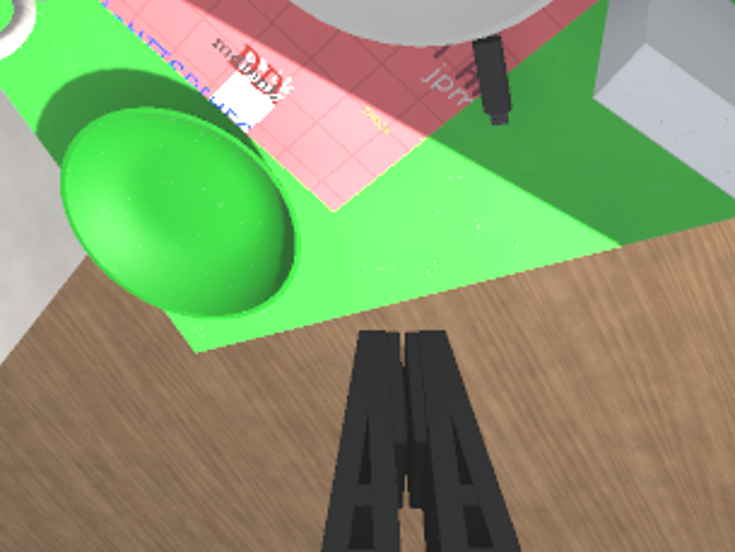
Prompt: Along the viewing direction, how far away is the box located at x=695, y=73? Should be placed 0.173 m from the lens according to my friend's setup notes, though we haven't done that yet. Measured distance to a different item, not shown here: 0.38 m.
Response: The z-distance from the camera to the box located at x=695, y=73 is 0.335 m.

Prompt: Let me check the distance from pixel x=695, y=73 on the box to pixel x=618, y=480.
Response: The Euclidean distance from pixel x=695, y=73 on the box to pixel x=618, y=480 measures 1.626 m.

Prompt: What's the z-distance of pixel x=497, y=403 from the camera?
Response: The distance from the camera to pixel x=497, y=403 is 1.821 m.

